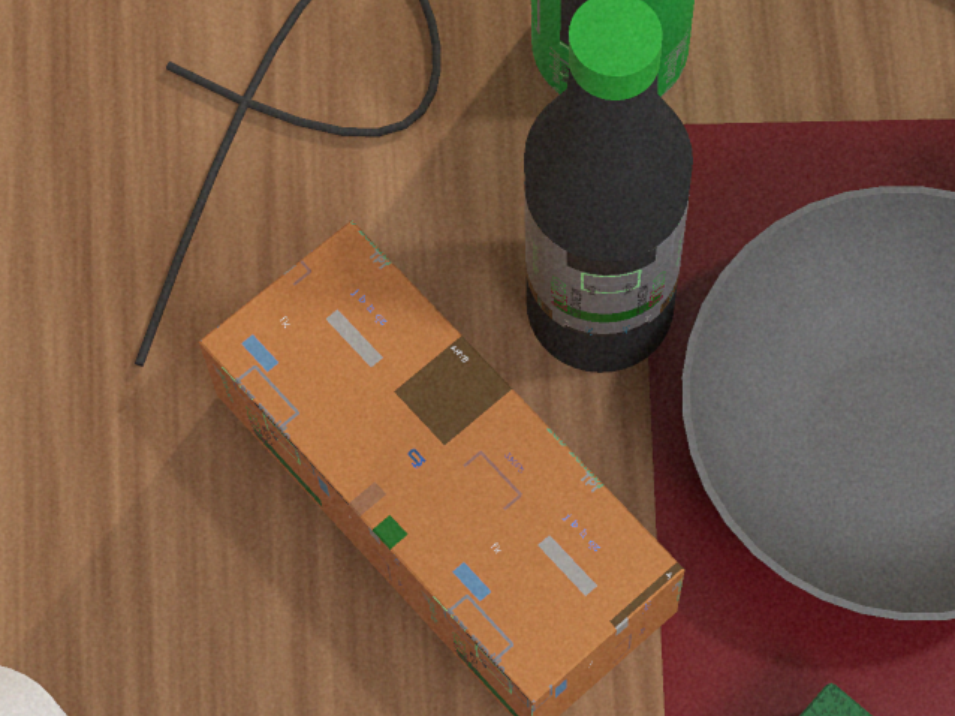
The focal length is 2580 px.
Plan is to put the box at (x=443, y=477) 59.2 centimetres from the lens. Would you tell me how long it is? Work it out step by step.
Depth ~ 97.6 cm
Endpoints: (270, 286), (617, 664)
Size in pixels = sqrt((617 - 270)**2 + (664 - 286)**2) = 513 px
True size = depth * size in pixels / focal length = 97.6 * 513 / 2580 = 19.4 cm
